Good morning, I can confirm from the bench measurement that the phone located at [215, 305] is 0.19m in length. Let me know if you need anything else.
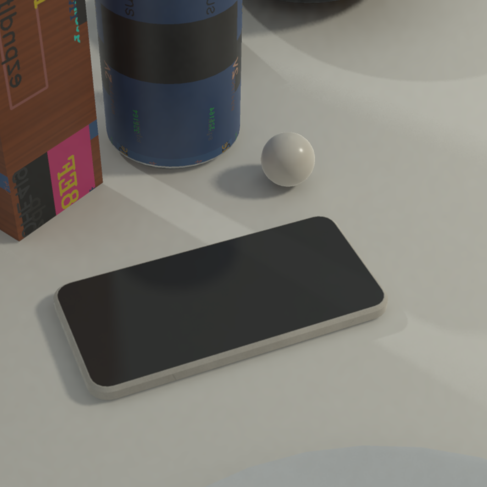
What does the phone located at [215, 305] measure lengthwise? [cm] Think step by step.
Real size ≈ 19.0 cm (as stated)
There's nothing to calculate: the length is 19.0 cm.
